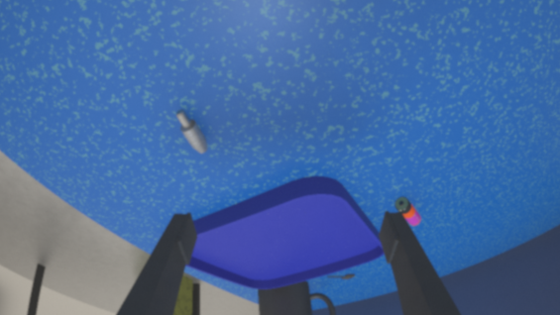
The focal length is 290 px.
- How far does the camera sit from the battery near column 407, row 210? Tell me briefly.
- Estimated at 10 inches.
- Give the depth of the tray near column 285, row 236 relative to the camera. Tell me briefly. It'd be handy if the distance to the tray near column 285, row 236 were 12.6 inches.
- About 11.5 inches.
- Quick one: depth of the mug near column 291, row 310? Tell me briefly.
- Approximately 15.4 inches.
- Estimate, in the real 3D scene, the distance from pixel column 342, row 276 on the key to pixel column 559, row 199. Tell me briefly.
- About 17.4 inches.
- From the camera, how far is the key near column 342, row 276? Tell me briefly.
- Maybe 17.3 inches.
